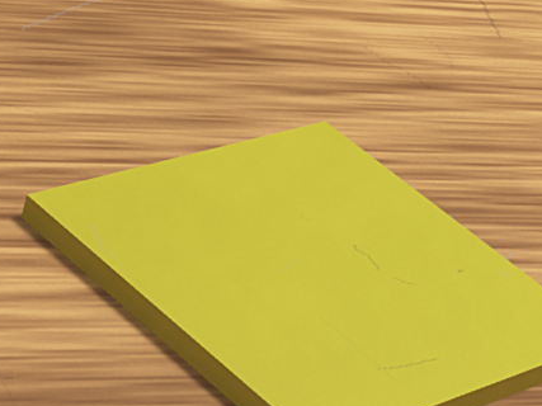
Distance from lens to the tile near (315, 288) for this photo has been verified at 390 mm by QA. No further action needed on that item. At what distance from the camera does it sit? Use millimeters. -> 390 mm.
